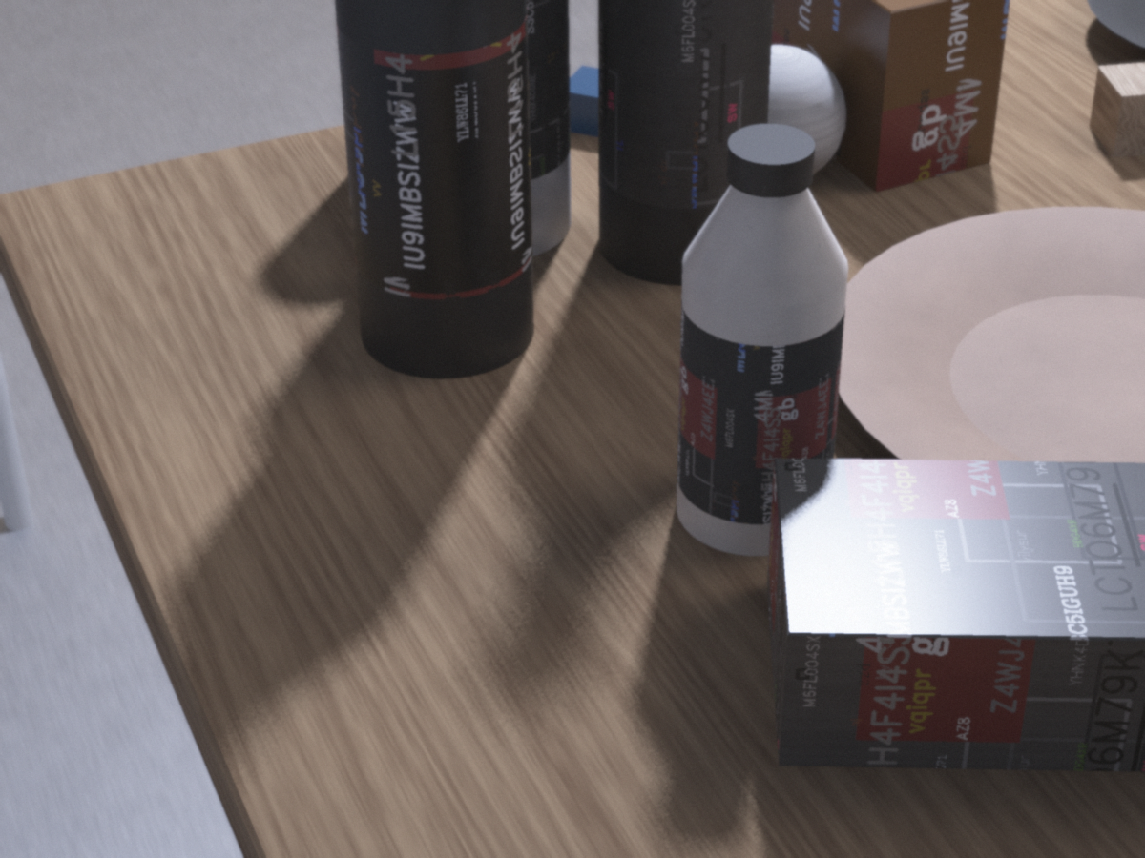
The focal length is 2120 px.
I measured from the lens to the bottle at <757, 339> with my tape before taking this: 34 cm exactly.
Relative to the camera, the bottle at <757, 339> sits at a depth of 34 cm.
